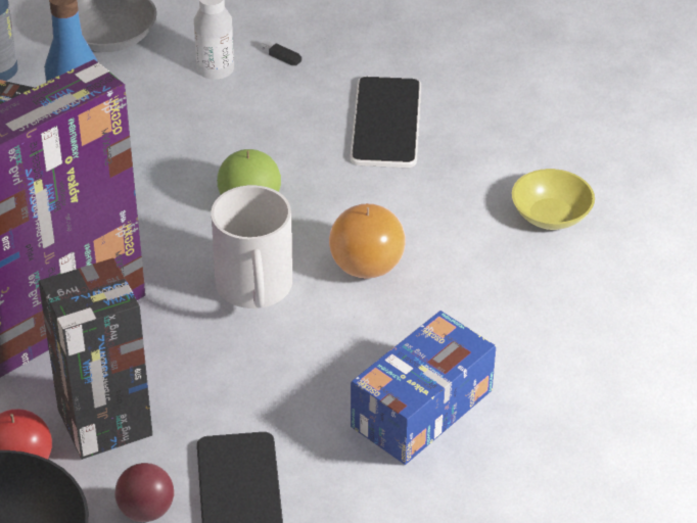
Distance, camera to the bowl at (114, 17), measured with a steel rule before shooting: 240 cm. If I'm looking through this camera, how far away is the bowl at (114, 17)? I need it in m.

2.4 m

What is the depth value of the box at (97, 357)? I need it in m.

1.79 m

